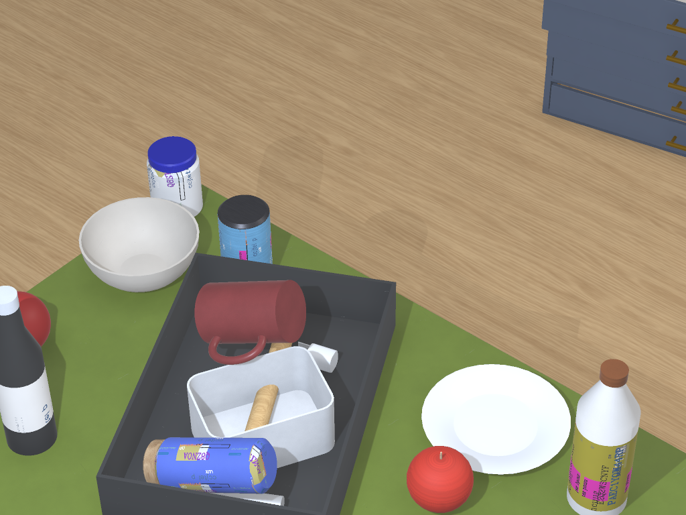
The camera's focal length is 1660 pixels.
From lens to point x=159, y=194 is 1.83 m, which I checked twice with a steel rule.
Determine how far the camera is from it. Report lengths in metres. 1.83 m
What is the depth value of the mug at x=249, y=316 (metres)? ~1.59 m
